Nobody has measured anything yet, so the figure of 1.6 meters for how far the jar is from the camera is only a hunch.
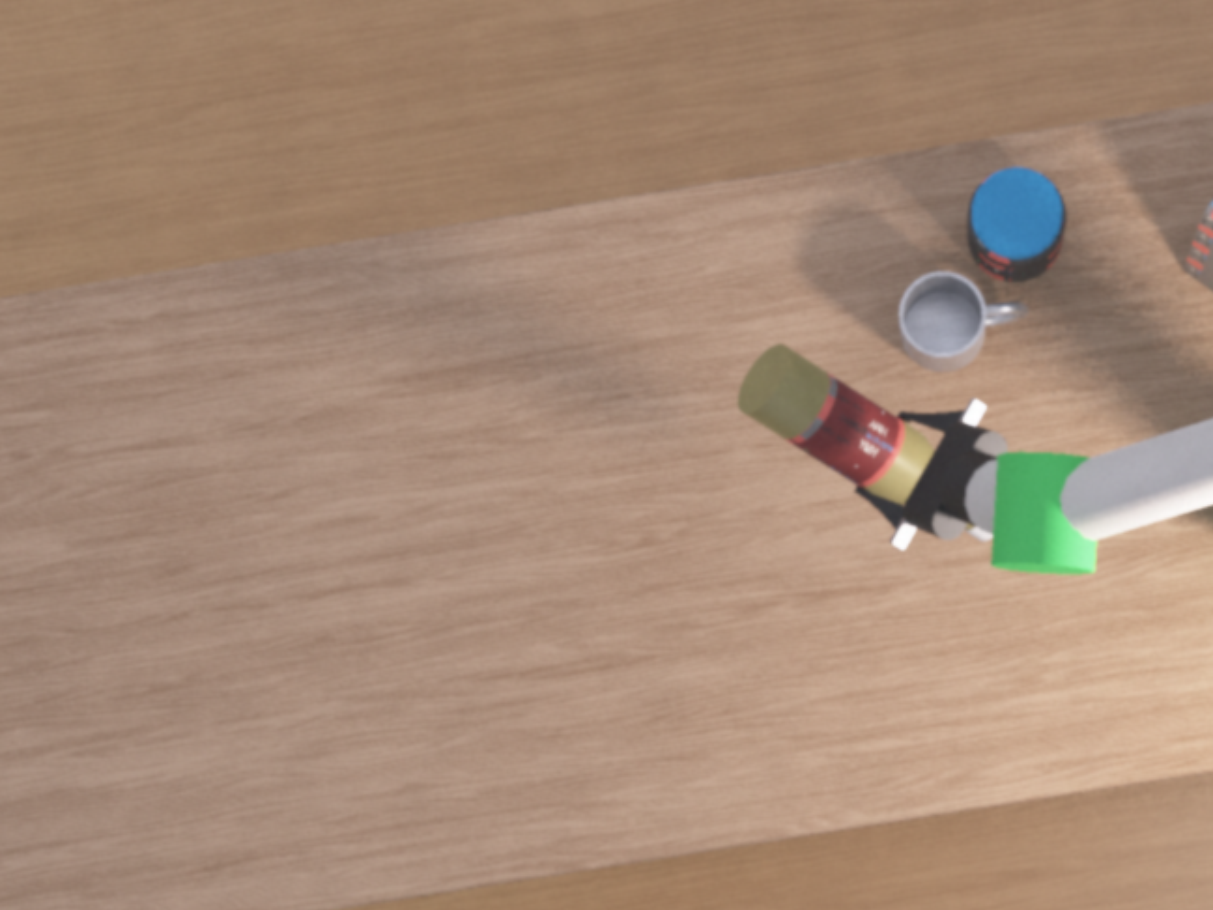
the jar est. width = 0.08 meters
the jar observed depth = 3.18 meters
